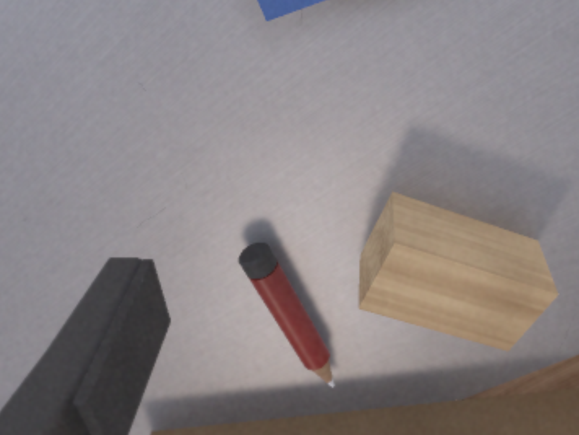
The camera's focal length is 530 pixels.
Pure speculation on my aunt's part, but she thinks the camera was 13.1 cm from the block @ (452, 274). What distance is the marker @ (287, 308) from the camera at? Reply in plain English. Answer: The distance between the lens and the marker @ (287, 308) is 22.6 cm.
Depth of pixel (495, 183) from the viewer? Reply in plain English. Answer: The z-distance from the camera to pixel (495, 183) is 19 cm.
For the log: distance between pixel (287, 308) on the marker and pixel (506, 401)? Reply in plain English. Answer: The Euclidean distance from pixel (287, 308) on the marker to pixel (506, 401) measures 13.4 cm.
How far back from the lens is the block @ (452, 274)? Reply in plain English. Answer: Relative to the camera, the block @ (452, 274) sits at a depth of 17.9 cm.
